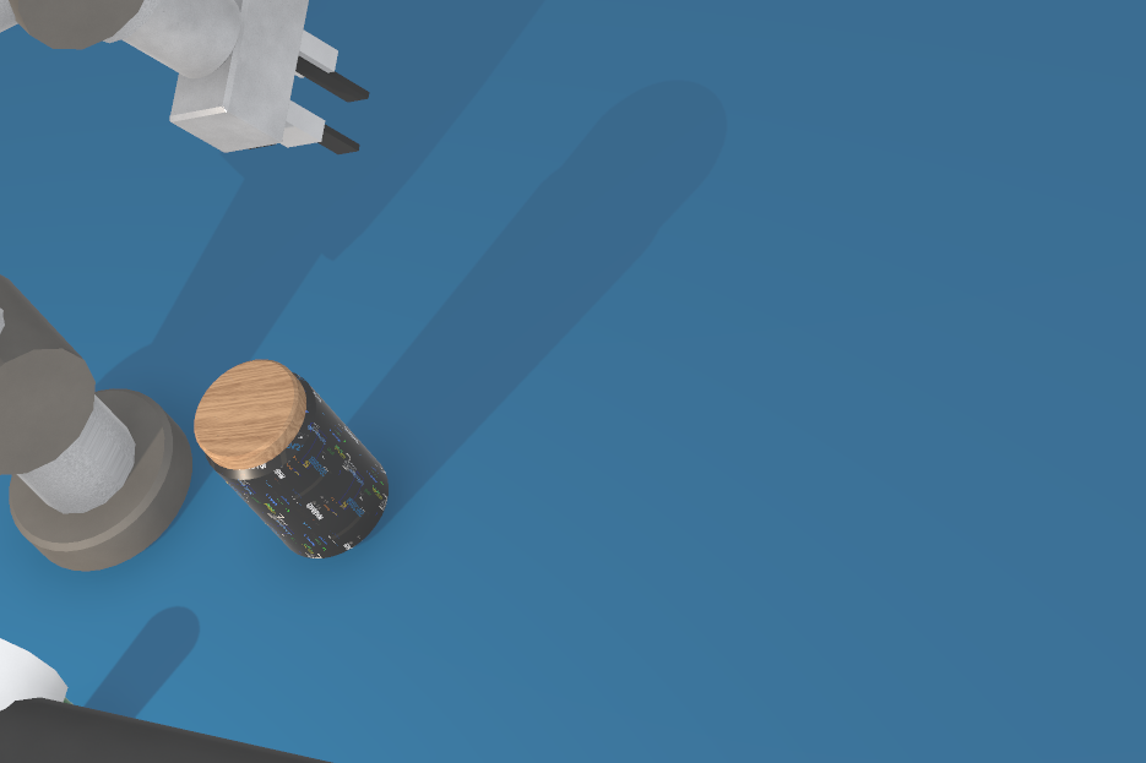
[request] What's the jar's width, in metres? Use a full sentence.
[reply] The jar measures 0.08 m across.
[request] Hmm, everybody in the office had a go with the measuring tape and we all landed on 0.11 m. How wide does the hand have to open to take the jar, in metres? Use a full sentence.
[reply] Width-wise, the jar comes in at 0.11 m.
